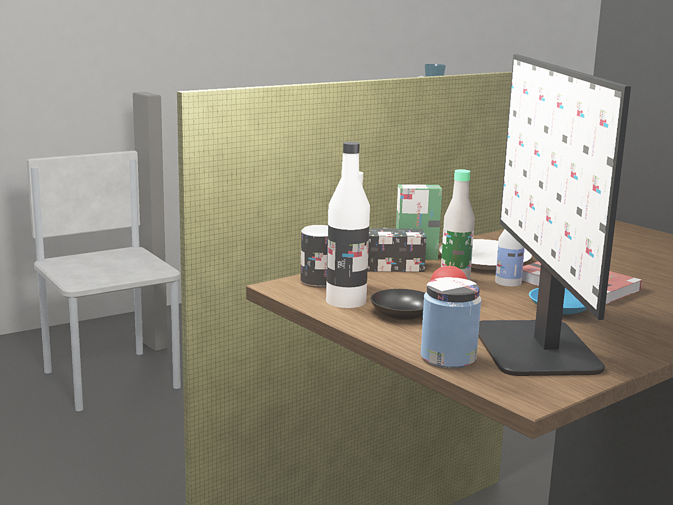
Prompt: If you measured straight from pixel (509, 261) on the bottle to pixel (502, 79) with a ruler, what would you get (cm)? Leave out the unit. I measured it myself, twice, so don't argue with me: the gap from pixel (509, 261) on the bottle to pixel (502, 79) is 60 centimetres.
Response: 60

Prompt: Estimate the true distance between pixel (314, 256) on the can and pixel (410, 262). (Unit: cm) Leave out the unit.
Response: 18

